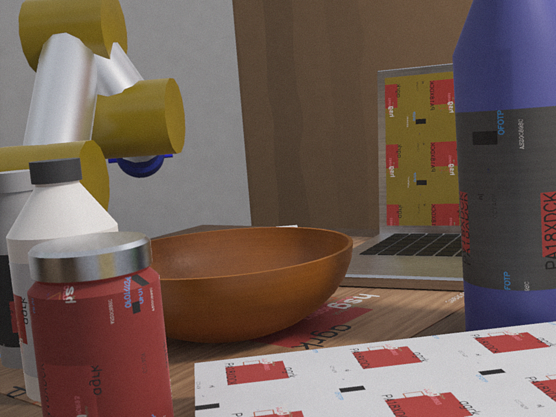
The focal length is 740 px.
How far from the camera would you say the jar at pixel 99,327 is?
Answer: about 32.4 cm
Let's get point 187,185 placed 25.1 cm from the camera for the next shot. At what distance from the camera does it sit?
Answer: about 328 cm
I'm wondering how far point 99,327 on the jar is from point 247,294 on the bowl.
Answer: about 15.5 cm
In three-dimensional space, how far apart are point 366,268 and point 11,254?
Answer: about 33.4 cm
